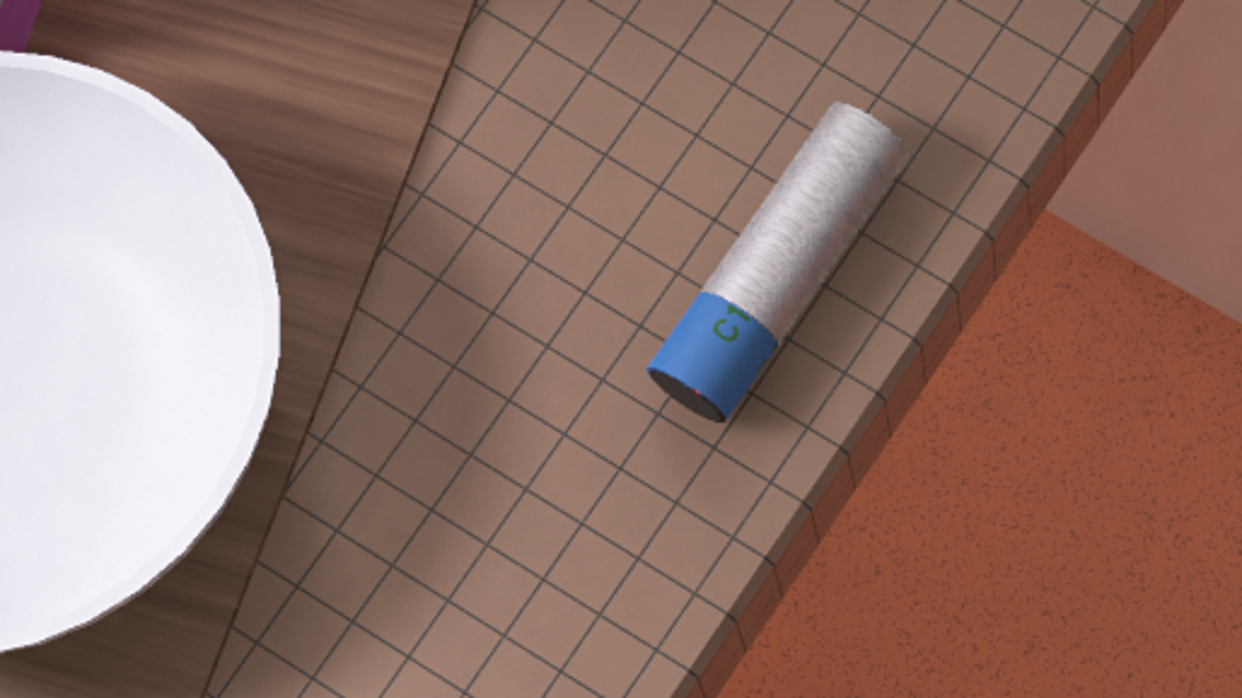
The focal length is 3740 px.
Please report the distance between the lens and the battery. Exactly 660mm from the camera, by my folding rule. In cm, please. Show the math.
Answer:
Distance = 66.0 cm (given)
No estimate is needed, so the answer is 66.0 cm.
